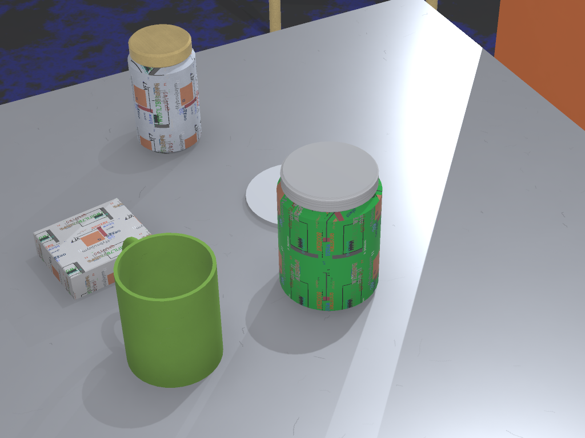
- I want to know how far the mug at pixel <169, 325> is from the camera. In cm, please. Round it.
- 87 centimeters
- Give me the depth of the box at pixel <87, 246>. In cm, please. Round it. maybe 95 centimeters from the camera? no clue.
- 101 centimeters
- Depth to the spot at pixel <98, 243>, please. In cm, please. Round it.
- 102 centimeters
